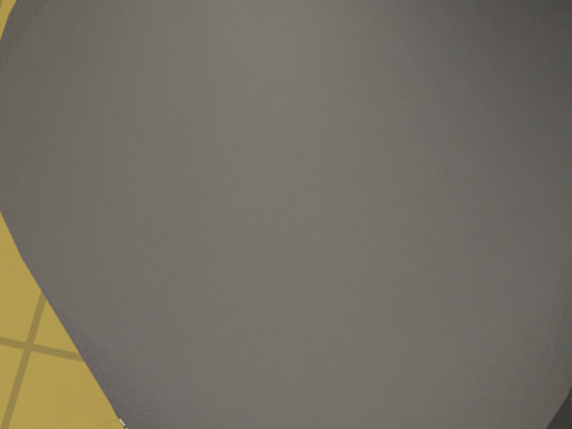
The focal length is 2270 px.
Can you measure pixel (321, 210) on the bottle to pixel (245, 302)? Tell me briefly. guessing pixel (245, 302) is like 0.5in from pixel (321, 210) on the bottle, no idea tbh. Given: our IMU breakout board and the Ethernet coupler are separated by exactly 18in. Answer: The direct distance between pixel (321, 210) on the bottle and pixel (245, 302) works out to 0.7in.
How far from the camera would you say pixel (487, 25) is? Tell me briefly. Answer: The z-distance from the camera to pixel (487, 25) is 11.1in.
